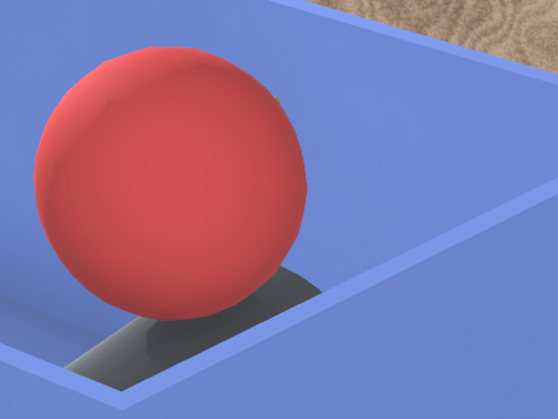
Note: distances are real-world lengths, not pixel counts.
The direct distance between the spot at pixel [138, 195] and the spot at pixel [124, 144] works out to 0.012 m.
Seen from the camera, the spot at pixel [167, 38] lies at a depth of 0.901 m.
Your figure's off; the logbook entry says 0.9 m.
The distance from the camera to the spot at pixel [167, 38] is 0.9 m.
